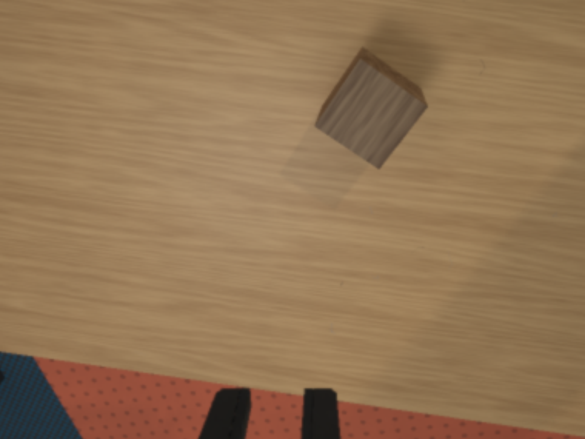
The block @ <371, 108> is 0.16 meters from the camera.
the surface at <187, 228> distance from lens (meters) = 0.22
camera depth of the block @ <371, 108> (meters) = 0.16
